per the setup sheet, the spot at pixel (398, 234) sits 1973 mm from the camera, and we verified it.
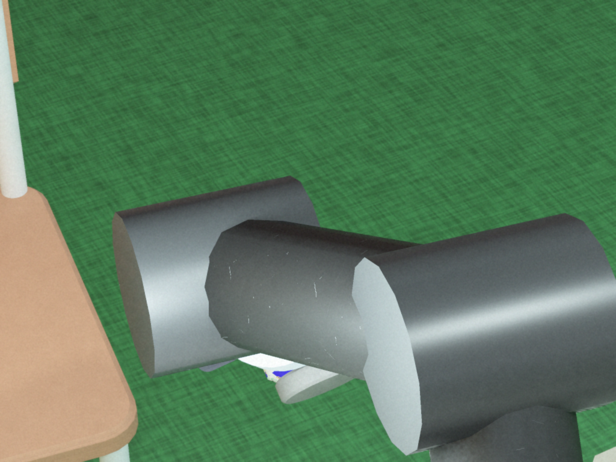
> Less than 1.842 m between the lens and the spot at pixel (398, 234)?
Nope
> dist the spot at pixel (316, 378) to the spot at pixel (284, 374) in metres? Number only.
0.019
